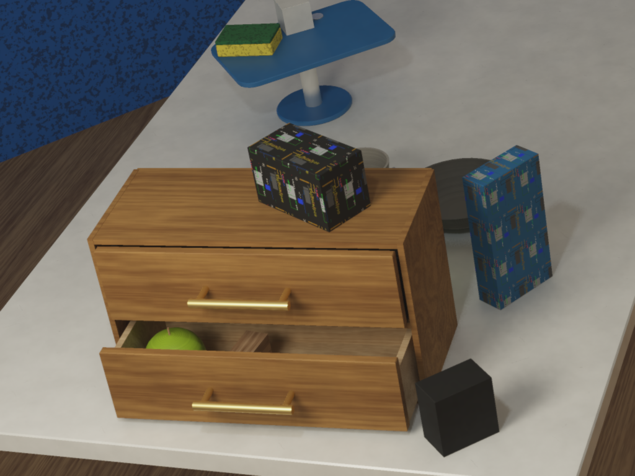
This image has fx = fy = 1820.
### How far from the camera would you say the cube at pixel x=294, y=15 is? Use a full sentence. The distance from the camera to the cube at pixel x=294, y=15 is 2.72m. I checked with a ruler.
The scene depth at the cube at pixel x=294, y=15 is 2.72m.

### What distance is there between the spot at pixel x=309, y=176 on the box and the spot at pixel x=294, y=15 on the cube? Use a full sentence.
Between the spot at pixel x=309, y=176 on the box and the spot at pixel x=294, y=15 on the cube, the distance is 0.76m.

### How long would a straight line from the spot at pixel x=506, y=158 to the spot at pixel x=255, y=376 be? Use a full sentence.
Between the spot at pixel x=506, y=158 and the spot at pixel x=255, y=376, the distance is 0.41m.

